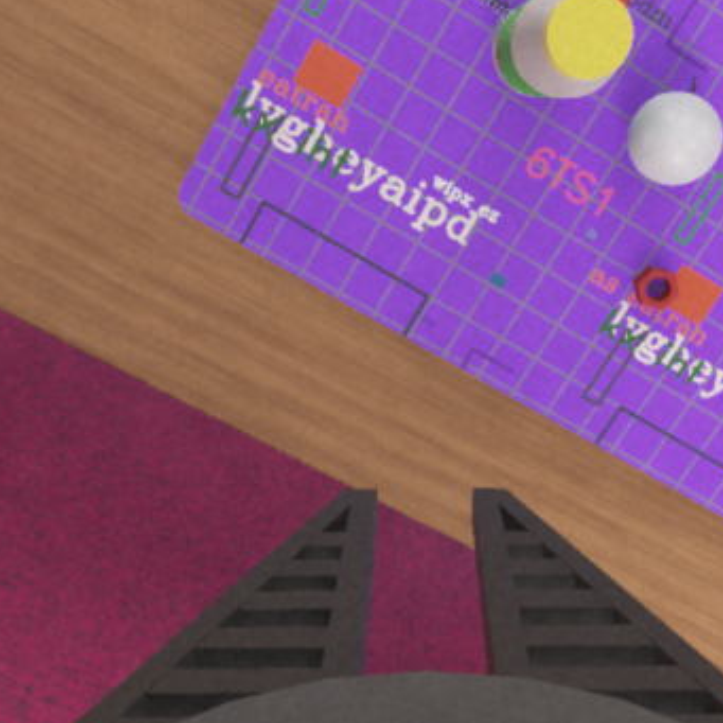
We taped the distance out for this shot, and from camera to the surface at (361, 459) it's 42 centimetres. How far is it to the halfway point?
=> 21 centimetres.
